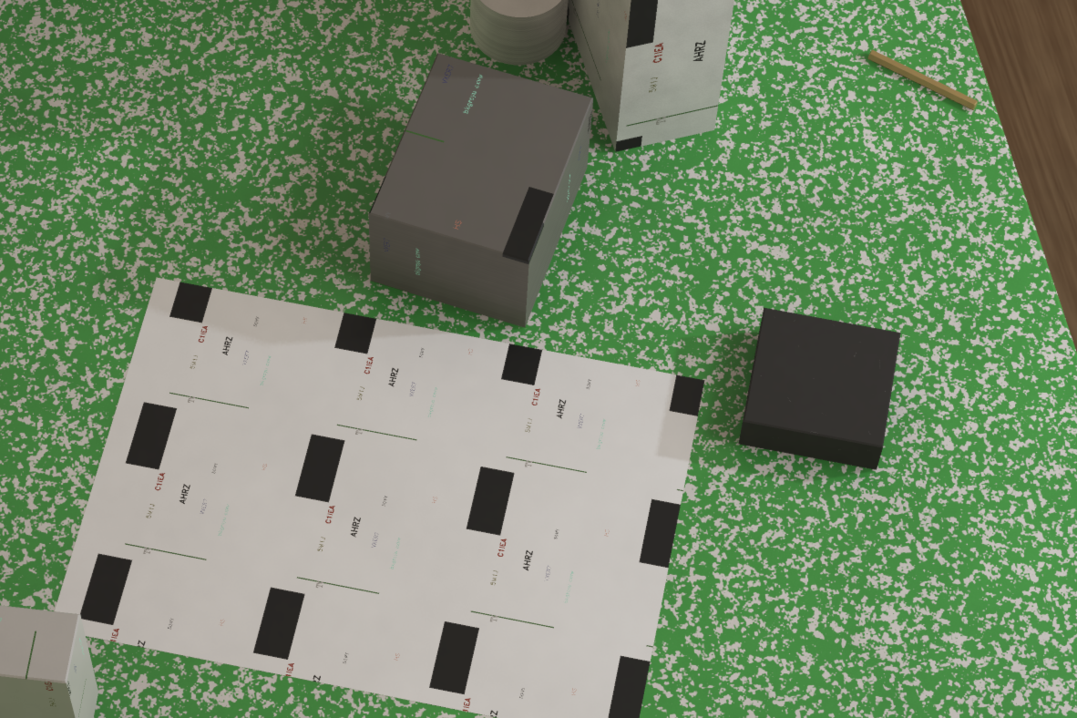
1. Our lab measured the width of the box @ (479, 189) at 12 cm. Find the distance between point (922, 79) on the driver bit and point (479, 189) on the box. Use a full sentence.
The vector from point (922, 79) on the driver bit to point (479, 189) on the box has a length of 33 cm.
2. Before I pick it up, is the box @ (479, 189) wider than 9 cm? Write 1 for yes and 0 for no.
1
